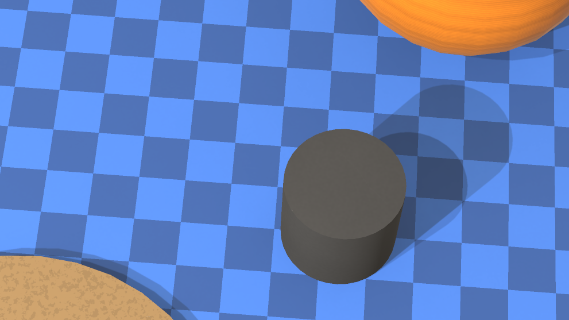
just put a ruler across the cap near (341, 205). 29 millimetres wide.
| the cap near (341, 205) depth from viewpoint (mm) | 379 |
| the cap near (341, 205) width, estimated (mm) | 29 |
